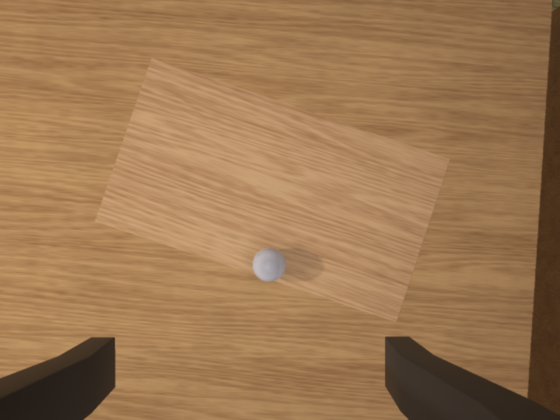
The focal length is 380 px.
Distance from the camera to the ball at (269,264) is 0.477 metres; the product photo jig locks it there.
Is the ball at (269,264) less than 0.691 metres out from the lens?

Yes

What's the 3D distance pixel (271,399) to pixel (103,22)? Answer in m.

0.566 metres

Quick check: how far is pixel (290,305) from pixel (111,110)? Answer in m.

0.363 metres

